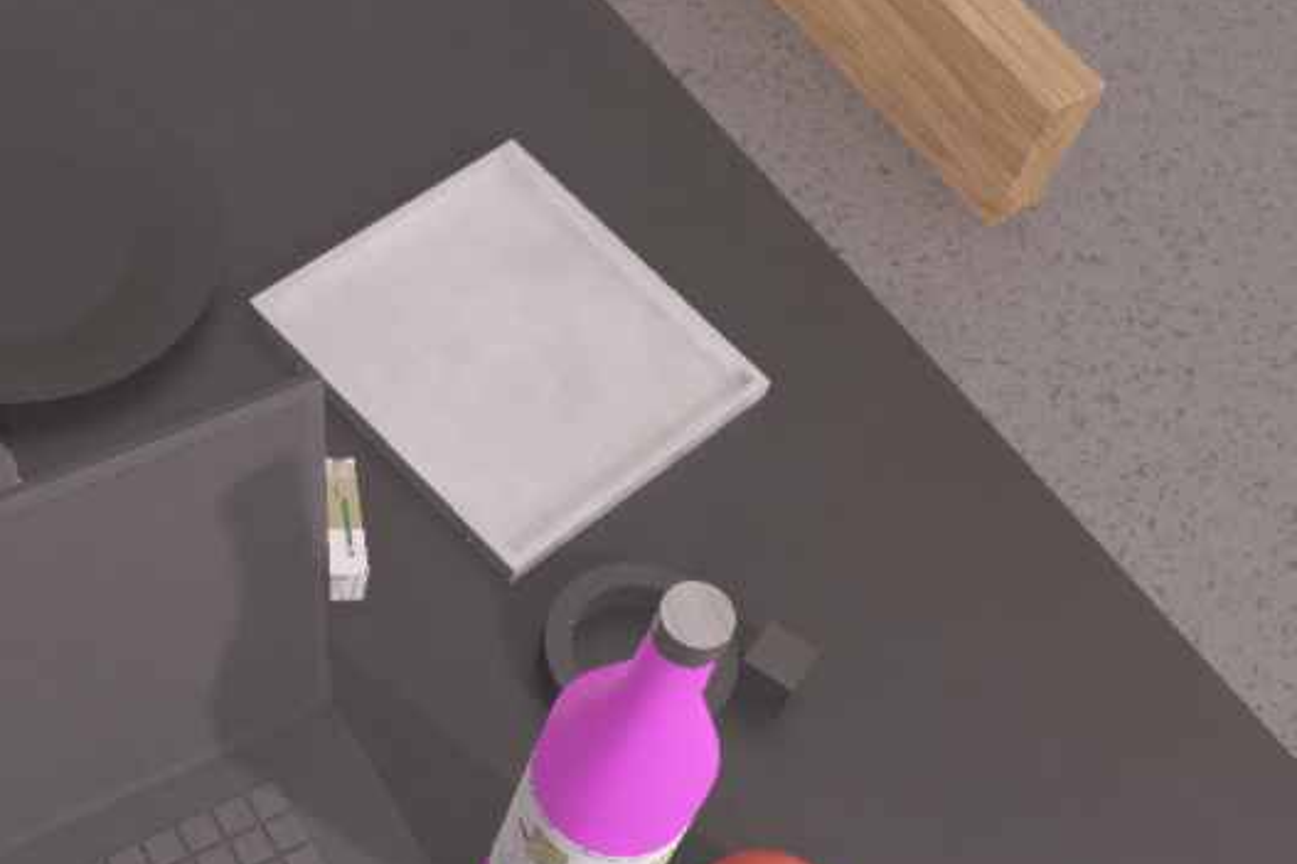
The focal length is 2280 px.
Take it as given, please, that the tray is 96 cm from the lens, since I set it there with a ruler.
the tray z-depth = 96 cm
